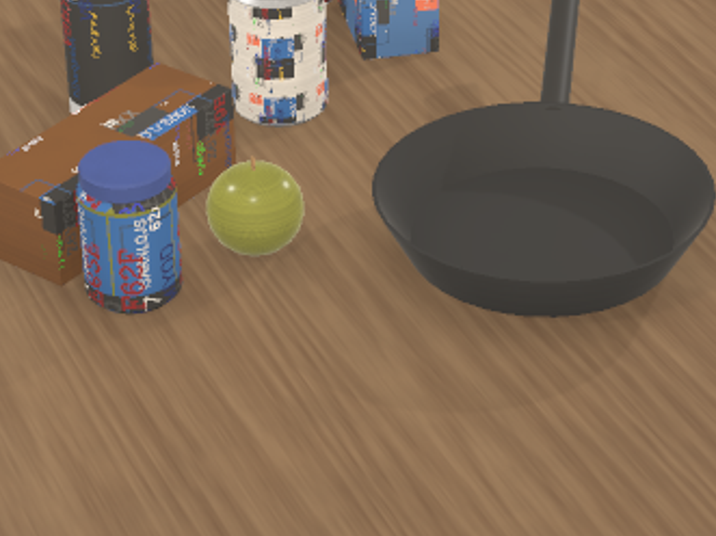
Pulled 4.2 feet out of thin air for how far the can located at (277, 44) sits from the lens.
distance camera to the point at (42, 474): 5 feet
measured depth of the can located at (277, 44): 6 feet
